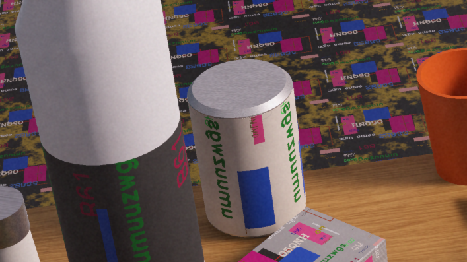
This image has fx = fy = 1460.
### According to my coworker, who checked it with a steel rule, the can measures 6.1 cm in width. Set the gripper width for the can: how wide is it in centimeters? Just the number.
6.1

